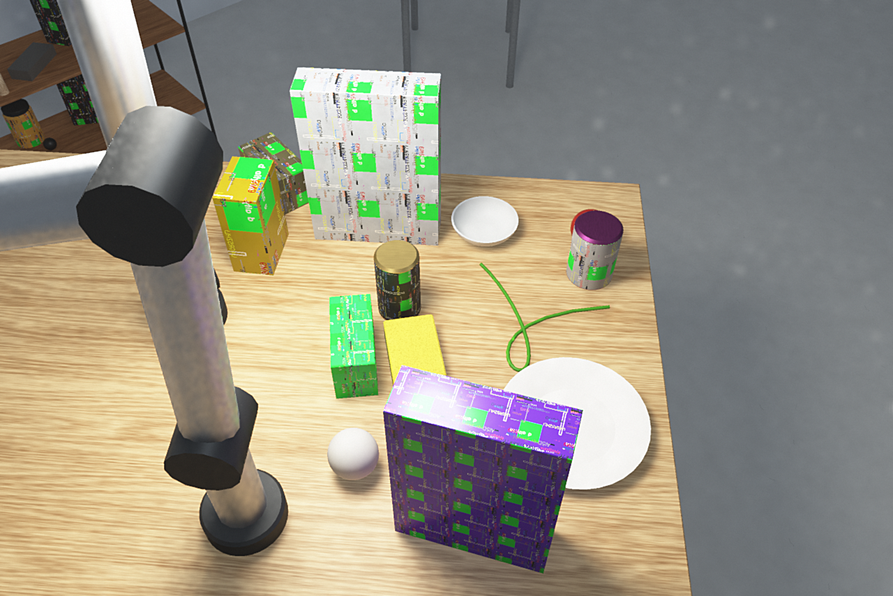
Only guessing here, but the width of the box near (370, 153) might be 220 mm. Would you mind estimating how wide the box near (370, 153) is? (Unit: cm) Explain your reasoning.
Distance: about 117.8 cm
Edges: (301, 156), (440, 156)
Size in the image = 440 - 301 = 139 px
Focal length: about 790 px
Actual size = distance * size in the image / focal length = 117.8 * 139 / 790 = 20.7 cm
